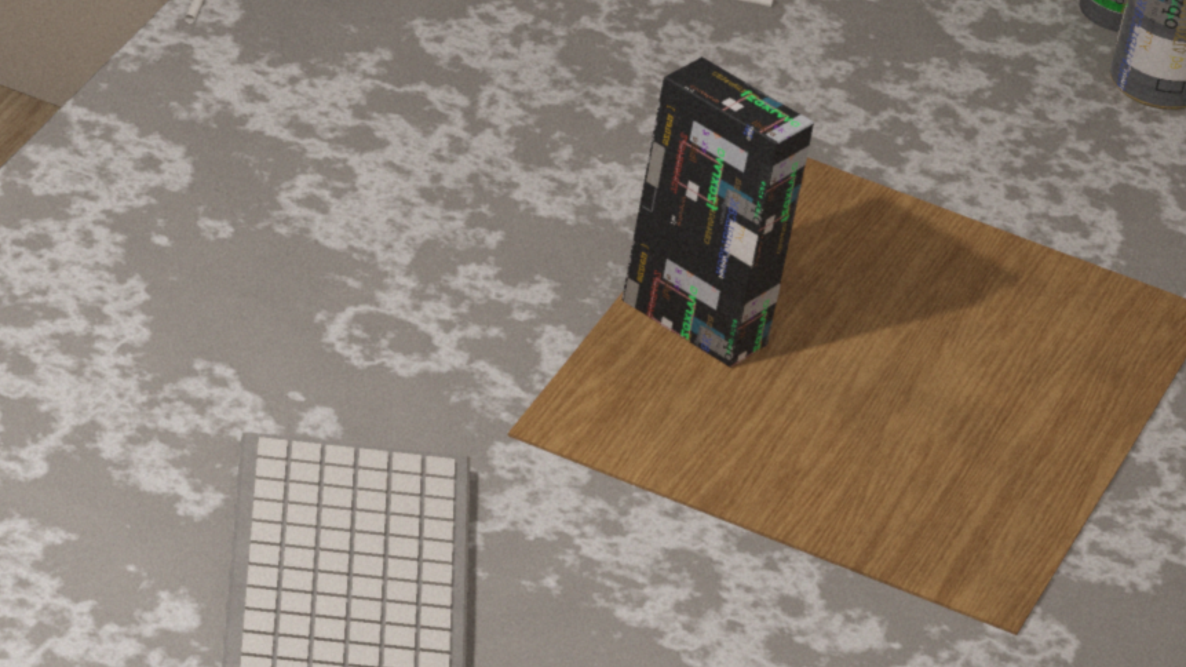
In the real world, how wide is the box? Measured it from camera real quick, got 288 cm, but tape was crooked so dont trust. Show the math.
Distance ≈ 286.4 cm
Opposite edges: (641, 196), (791, 227)
Span in pixels = √((791 − 641)² + (227 − 196)²) = 153 px
Focal length ≈ 4850 px
Physical span = distance × span in pixels / focal length = 286.4 × 153 / 4850 = 9.0 cm
